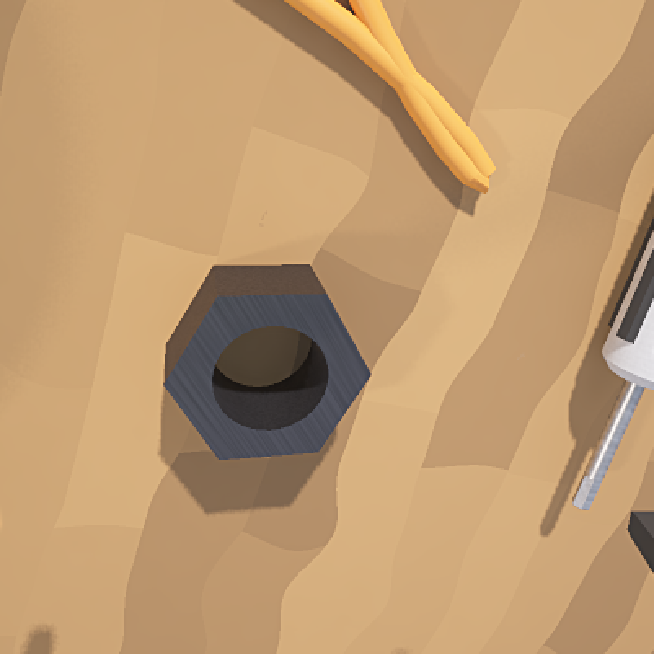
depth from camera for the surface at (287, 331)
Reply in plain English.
It's 15.7 centimeters away.
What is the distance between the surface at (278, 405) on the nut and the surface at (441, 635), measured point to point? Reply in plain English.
Roughly 11 centimeters in a straight line.
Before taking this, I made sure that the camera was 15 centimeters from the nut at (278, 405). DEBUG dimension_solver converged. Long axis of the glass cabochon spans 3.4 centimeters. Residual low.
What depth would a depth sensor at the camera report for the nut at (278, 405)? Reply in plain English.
The camera is 15 centimeters from the nut at (278, 405).
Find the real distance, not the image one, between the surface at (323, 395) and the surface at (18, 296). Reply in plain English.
I get 6.8 centimeters.
